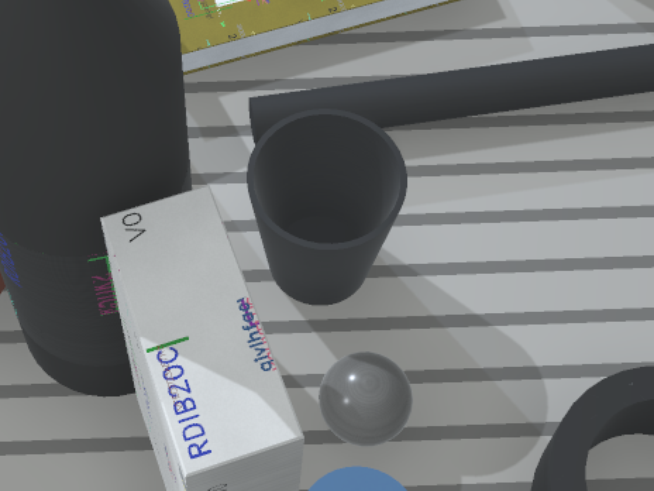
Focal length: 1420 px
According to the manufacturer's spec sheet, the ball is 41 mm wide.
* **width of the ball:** 41 mm.
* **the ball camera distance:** 624 mm.
